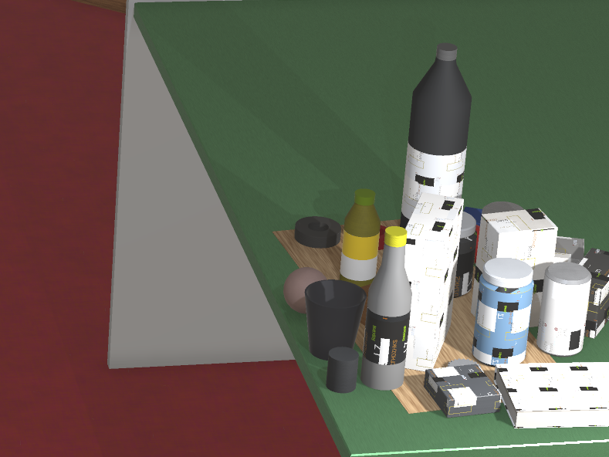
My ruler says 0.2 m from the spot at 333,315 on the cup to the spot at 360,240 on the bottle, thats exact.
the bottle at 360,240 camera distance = 4.12 m
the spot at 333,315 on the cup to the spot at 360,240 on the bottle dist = 0.2 m
